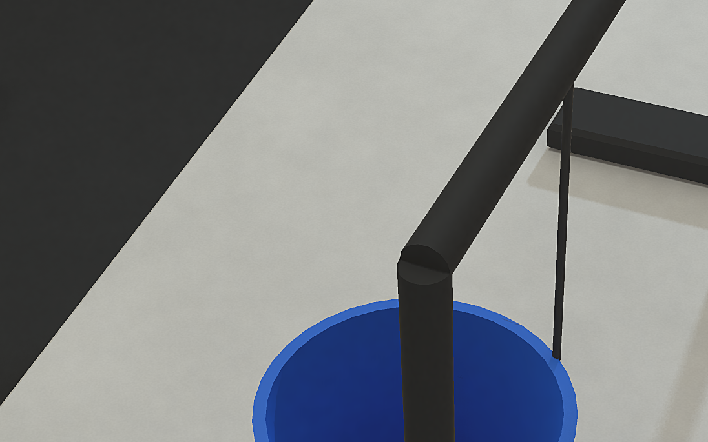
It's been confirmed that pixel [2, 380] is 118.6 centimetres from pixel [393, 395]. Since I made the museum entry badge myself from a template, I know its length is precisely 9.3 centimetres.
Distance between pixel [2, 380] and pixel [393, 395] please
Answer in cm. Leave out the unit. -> 118.6
